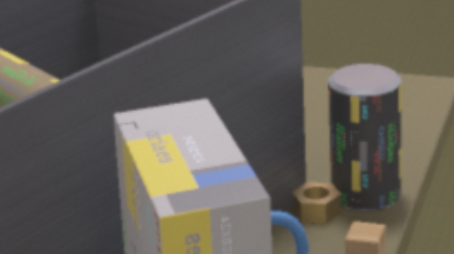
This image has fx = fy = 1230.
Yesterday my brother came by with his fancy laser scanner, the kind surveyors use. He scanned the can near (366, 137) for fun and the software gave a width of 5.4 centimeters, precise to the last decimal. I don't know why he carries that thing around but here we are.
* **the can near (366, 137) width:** 5.4 centimeters
